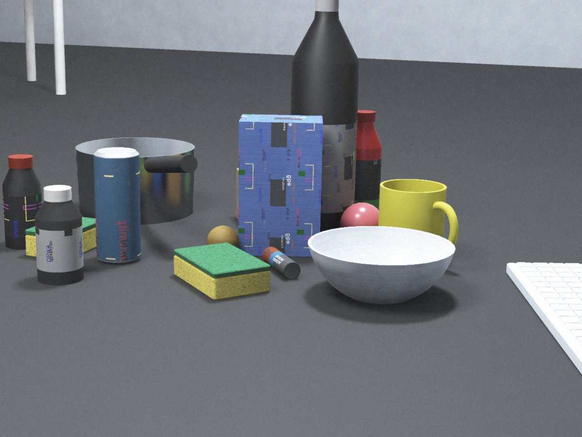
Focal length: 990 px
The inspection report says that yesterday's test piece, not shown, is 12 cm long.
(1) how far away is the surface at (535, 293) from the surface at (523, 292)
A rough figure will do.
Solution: 3 cm
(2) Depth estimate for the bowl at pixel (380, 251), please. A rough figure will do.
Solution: 115 cm
